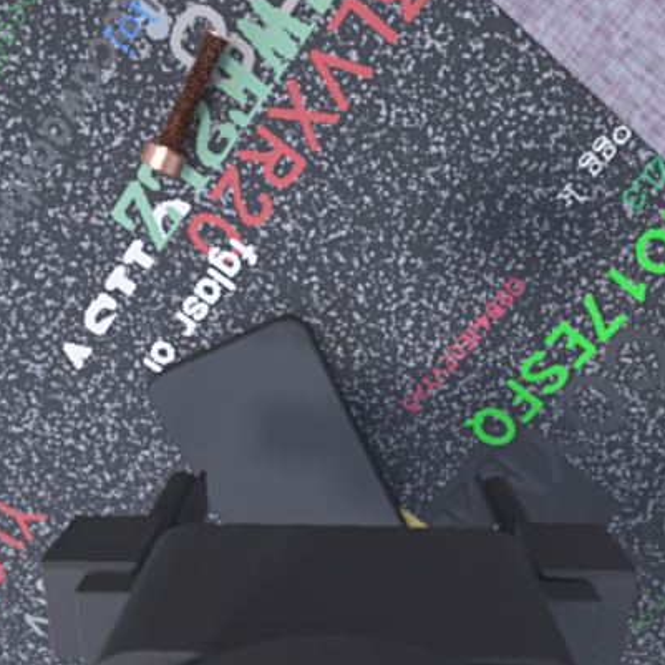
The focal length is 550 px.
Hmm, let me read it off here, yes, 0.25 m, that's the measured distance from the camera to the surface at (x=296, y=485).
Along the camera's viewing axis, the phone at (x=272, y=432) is 0.242 m out.
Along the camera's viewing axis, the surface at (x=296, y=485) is 0.25 m out.
